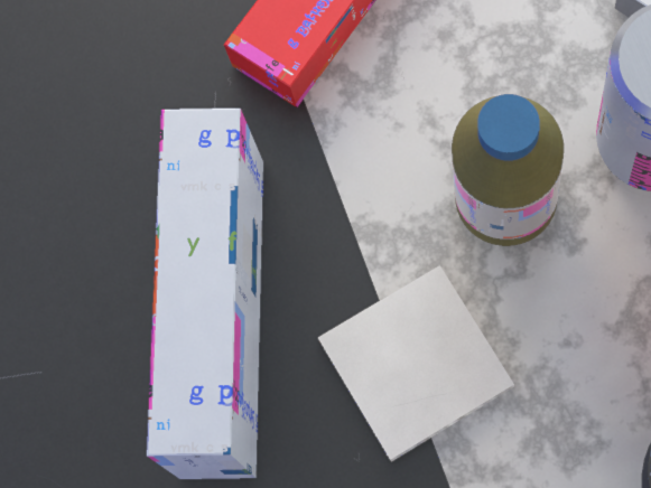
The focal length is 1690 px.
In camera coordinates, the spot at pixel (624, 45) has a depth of 32.2 inches.
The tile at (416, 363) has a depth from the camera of 35.5 inches.
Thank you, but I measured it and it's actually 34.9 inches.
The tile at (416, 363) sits 34.9 inches from the camera.
